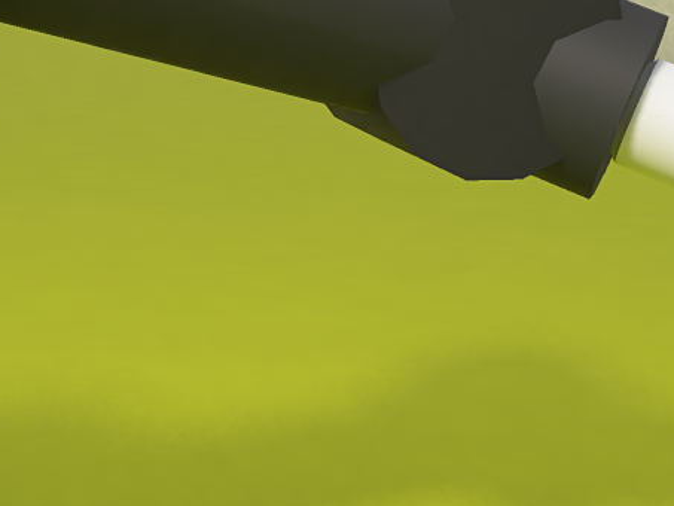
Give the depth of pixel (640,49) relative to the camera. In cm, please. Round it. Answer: Approximately 52 cm
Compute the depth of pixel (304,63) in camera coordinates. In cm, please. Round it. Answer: Approximately 48 cm
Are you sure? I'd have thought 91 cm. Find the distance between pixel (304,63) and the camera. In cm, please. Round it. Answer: Approximately 48 cm
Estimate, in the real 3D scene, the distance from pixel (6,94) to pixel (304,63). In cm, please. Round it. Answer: Approximately 209 cm
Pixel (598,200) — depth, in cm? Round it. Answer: Approximately 172 cm
